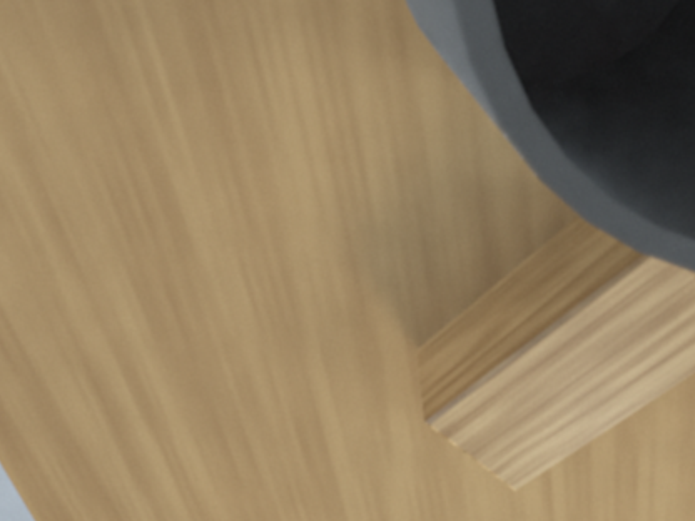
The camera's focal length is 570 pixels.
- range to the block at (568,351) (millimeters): 143
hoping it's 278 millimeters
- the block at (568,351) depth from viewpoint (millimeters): 143
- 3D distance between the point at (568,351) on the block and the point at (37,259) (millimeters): 158
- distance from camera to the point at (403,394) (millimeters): 195
